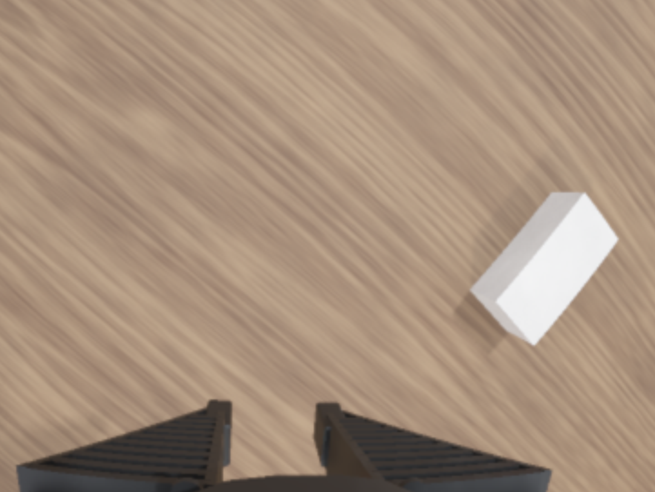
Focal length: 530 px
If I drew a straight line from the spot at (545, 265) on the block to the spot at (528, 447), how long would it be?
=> 0.134m
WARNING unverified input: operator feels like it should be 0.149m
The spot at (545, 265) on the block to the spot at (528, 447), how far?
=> 0.134m
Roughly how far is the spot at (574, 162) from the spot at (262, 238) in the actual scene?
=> 0.2m
